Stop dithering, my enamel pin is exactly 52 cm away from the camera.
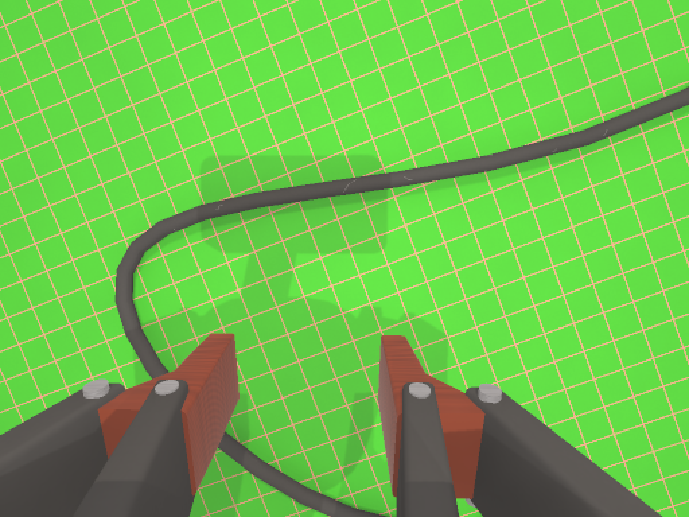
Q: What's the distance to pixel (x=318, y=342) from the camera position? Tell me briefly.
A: Pixel (x=318, y=342) is at a depth of 14.5 cm.
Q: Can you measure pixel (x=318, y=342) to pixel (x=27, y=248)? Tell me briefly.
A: Straight-line distance, pixel (x=318, y=342) to pixel (x=27, y=248): 12.9 cm.
